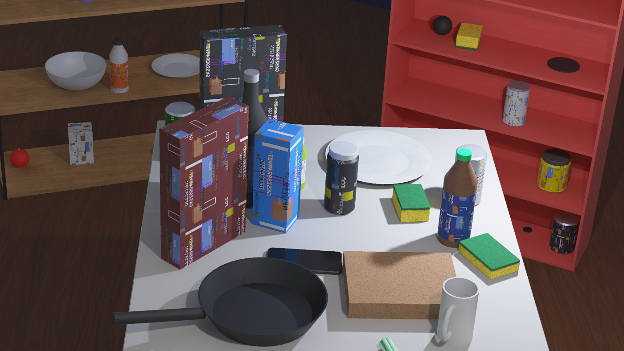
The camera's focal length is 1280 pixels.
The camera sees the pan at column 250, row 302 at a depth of 2.41m.
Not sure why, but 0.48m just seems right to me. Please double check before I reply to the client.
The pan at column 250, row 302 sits 2.41m from the camera.
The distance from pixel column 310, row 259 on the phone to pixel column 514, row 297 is 0.4m.
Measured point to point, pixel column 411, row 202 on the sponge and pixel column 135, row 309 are 0.64m apart.
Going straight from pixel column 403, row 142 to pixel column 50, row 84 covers 1.5m.
